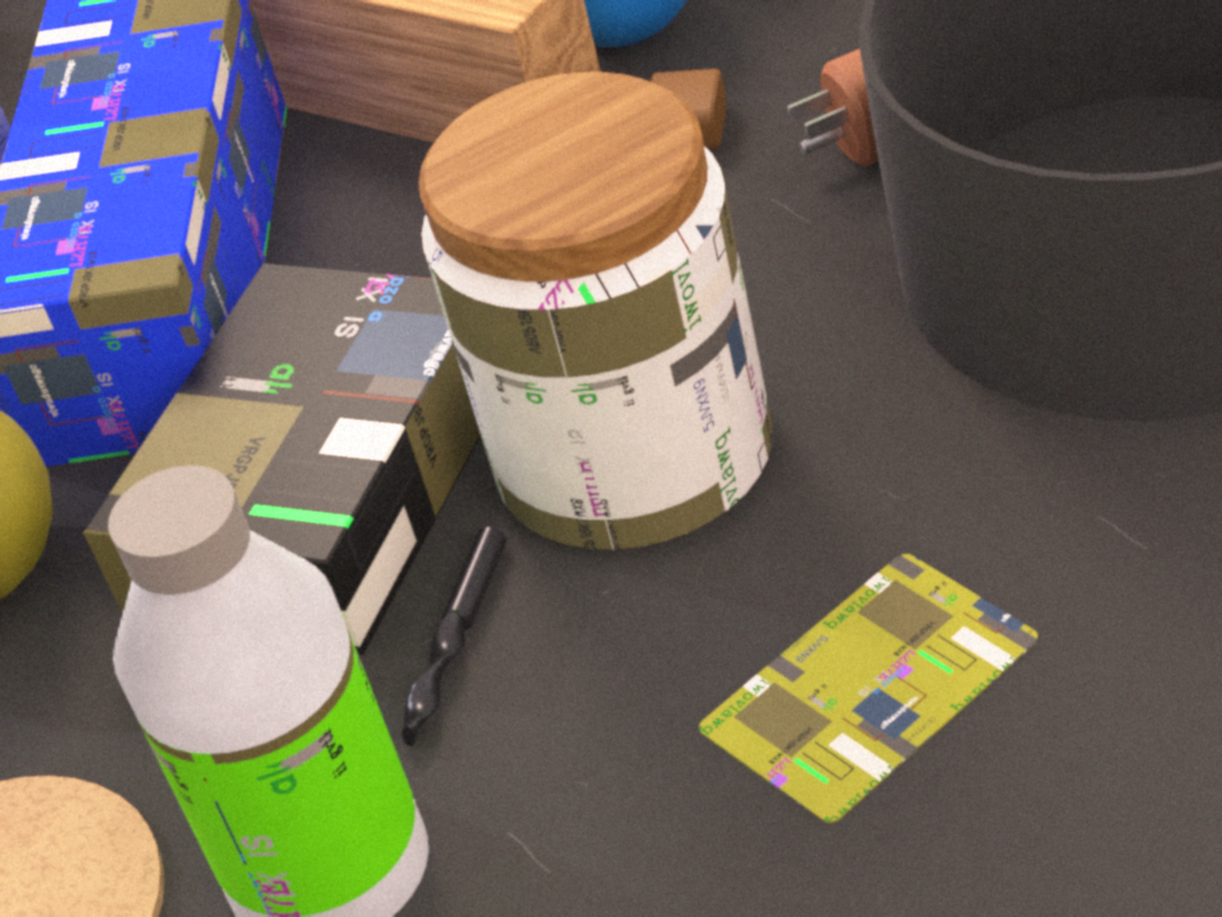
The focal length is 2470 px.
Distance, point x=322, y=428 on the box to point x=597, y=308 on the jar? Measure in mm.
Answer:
about 116 mm
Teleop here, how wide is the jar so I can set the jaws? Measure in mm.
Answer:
about 85 mm
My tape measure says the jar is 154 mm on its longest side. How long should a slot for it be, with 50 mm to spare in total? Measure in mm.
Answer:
204 mm
